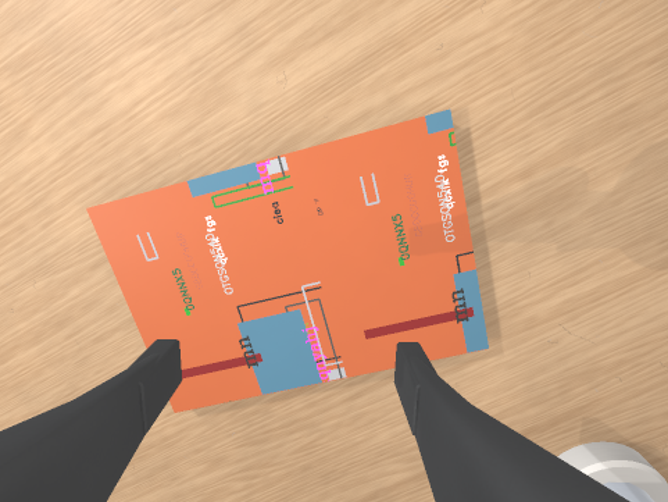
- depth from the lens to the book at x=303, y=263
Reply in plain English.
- The camera is 0.226 metres from the book at x=303, y=263.
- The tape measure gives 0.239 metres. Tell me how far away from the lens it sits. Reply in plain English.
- 0.239 metres, going by the figure you gave.
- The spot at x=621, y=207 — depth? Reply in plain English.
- That's 0.241 metres.
